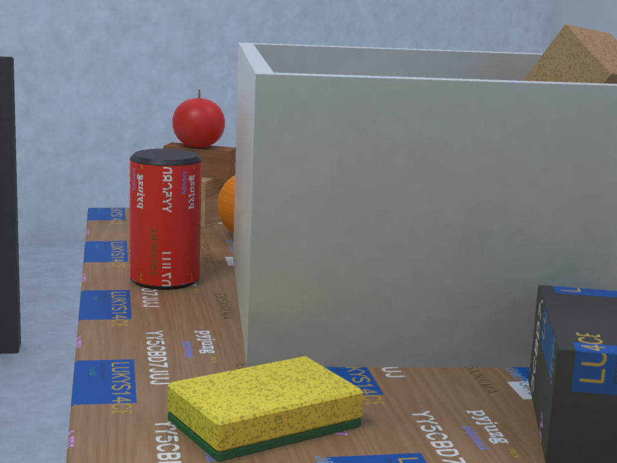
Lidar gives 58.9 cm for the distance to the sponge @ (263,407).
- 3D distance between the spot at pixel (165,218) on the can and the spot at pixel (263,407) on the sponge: 29.9 cm.
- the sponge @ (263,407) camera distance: 58.9 cm.
